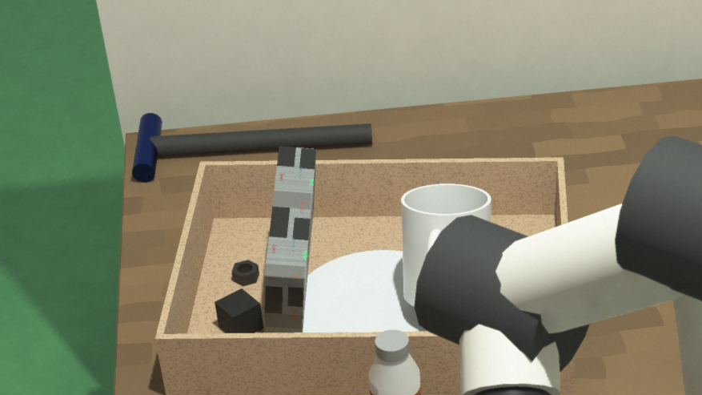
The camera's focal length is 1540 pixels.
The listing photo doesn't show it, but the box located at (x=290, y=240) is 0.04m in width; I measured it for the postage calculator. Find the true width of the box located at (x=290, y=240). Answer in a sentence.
The answer is 0.04m.
